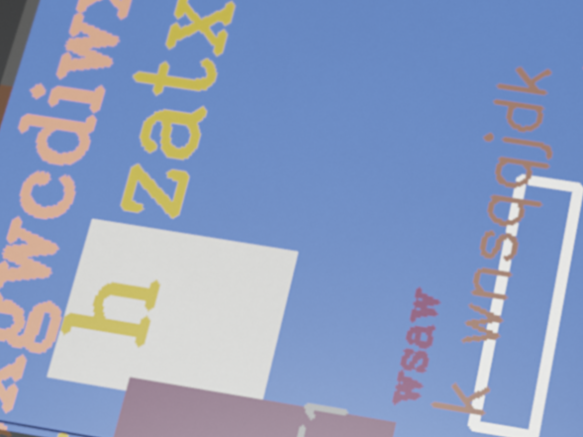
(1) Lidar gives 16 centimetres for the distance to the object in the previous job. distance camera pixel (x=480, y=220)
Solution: roughly 29.1 centimetres
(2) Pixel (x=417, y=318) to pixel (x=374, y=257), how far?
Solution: roughly 1.1 centimetres
